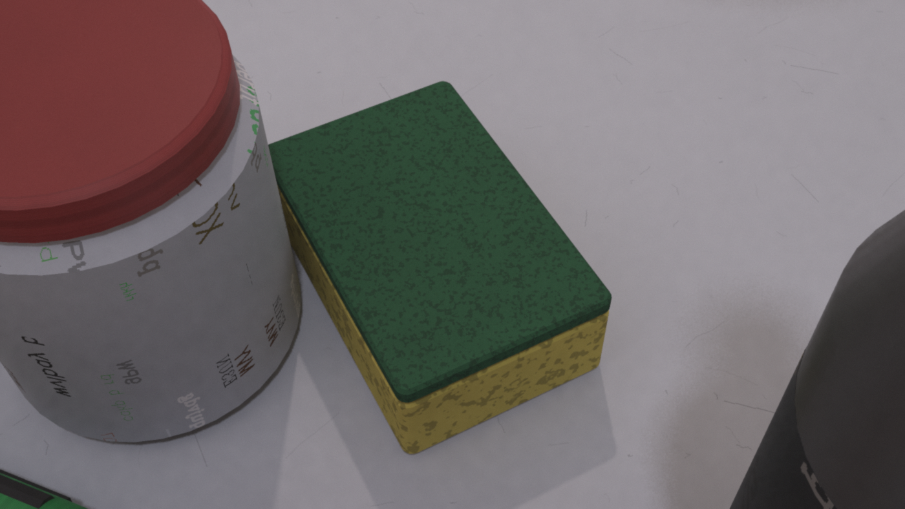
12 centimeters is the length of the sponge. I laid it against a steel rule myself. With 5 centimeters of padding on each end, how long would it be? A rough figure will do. It works out to 22 centimeters.
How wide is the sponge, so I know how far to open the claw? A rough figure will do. 8 centimeters wide.
